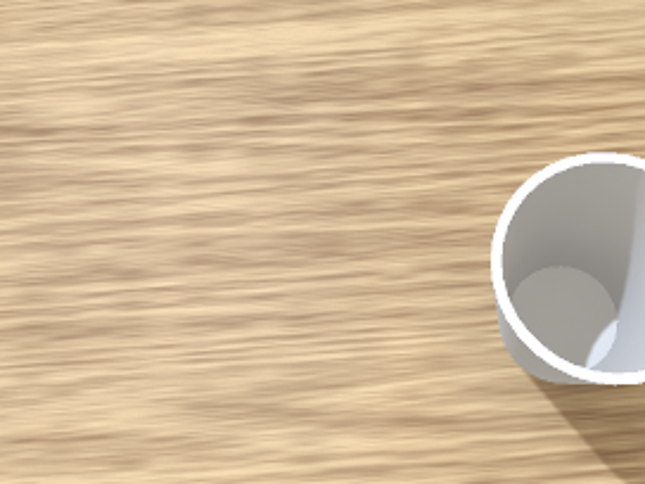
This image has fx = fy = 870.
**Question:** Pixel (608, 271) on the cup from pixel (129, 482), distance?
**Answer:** 190 mm

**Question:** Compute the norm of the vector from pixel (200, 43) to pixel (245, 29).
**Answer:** 20 mm

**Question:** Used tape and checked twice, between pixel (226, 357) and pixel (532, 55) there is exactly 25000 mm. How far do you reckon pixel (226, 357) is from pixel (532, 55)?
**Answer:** About 173 mm, going by the photo. Is 25000 mm a typo?

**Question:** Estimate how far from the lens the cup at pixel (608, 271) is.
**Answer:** 309 mm

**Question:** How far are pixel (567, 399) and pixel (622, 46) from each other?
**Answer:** 147 mm

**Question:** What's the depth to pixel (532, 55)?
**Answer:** 353 mm

